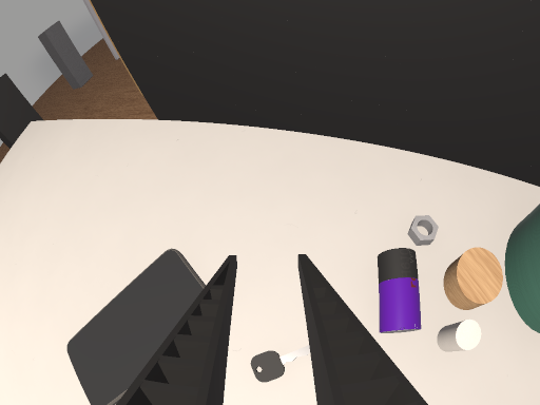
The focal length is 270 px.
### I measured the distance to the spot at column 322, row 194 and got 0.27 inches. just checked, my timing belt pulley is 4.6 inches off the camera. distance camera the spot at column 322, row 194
About 8.2 inches, going by the photo. Is 0.27 inches a typo?

